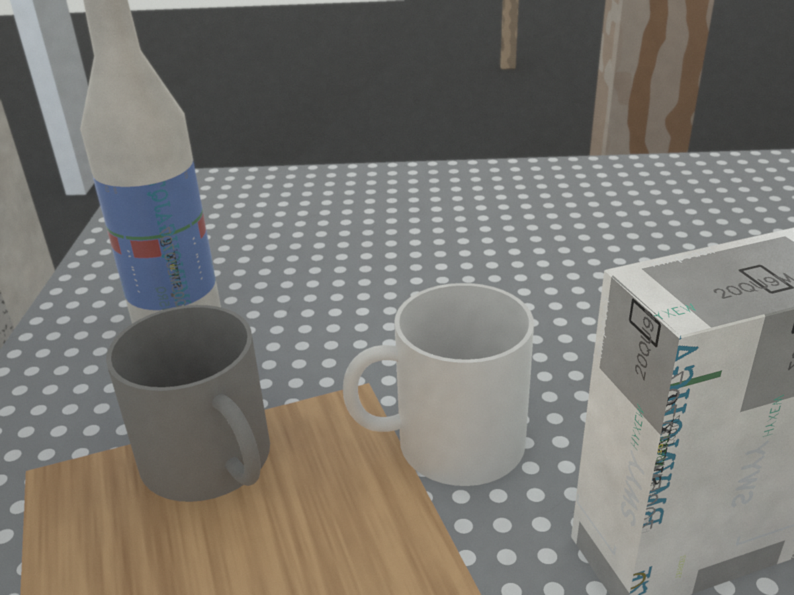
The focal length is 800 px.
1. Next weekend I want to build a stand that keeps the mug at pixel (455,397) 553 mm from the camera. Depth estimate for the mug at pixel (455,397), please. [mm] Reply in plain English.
Depth: 487 millimetres.
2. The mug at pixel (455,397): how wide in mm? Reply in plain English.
I'd estimate 118 millimetres.
